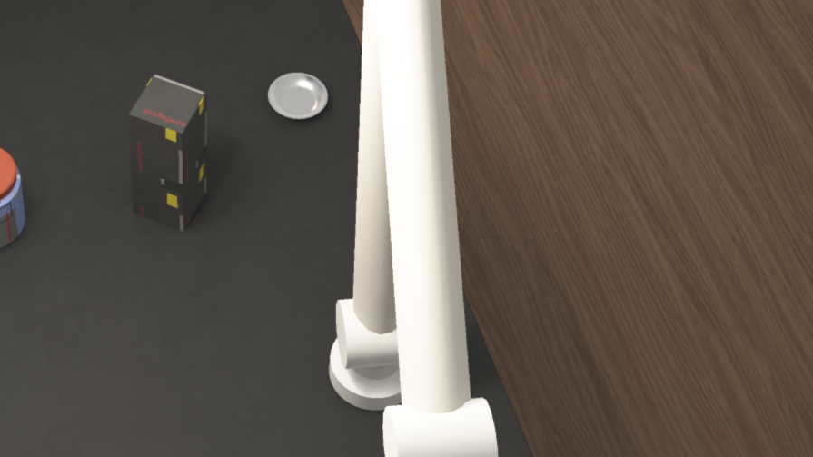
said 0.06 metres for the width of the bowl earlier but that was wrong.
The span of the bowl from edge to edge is 0.08 metres.
